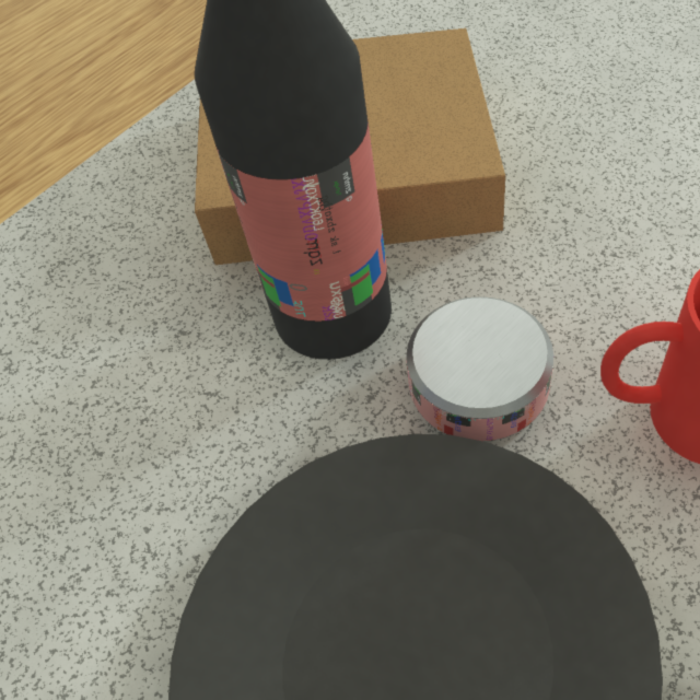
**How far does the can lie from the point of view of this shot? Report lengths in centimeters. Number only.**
46.2

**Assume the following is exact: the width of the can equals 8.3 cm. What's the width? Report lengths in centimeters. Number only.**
8.3

